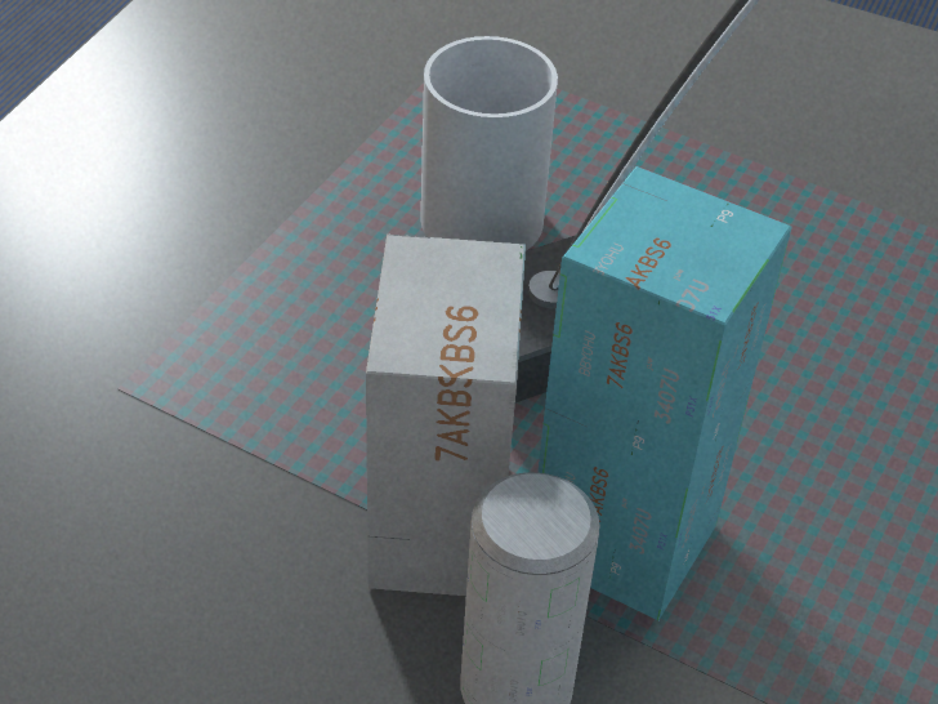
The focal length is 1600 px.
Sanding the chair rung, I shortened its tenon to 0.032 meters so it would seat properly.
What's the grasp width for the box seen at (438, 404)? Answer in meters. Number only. 0.064
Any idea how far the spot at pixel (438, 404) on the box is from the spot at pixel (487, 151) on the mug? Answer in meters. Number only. 0.251
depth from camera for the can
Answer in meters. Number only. 0.656
